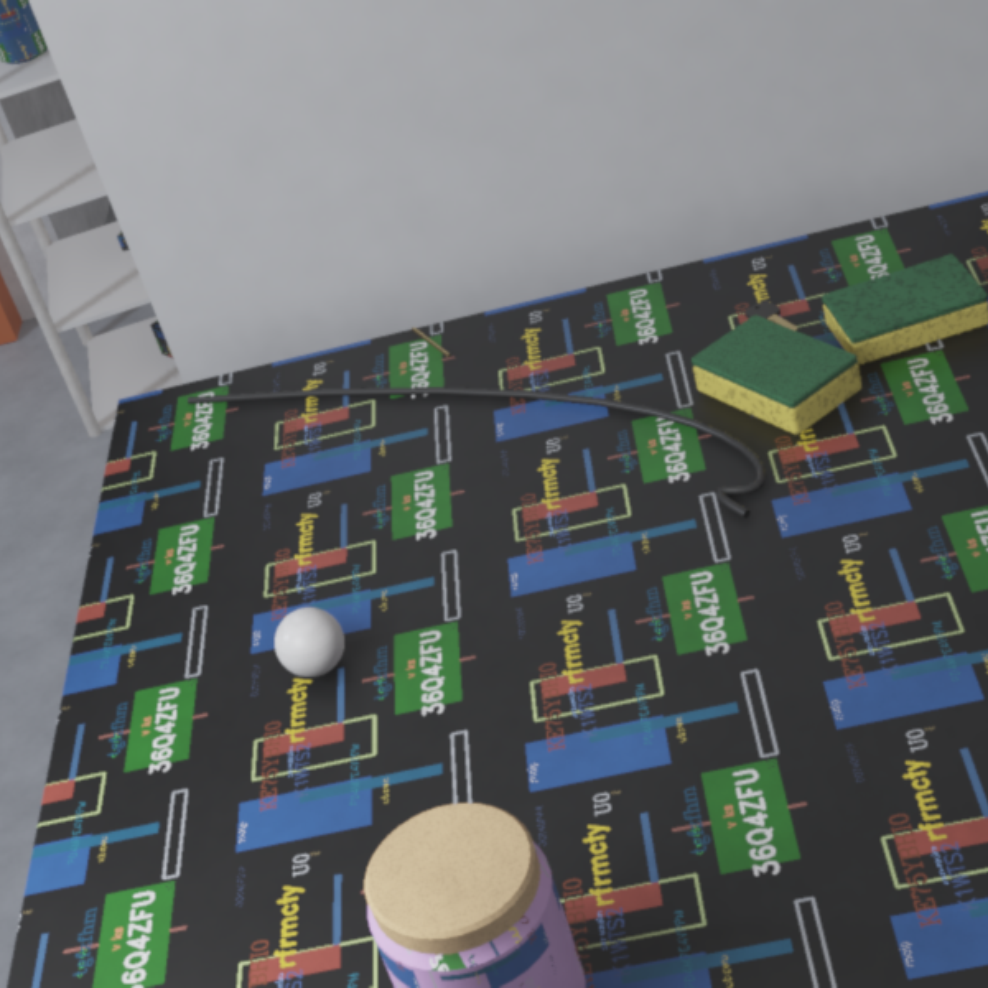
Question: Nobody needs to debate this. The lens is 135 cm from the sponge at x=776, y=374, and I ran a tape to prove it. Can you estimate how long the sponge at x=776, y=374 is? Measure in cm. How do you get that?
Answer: Distance = 135.0 cm (given)
Edges: (708, 347), (843, 401)
Size in pixels = √((843 − 708)² + (401 − 347)²) = 145 px
Focal length ≈ 1930 px
Real size = distance × size in pixels / focal length = 135.0 × 145 / 1930 = 10.1 cm
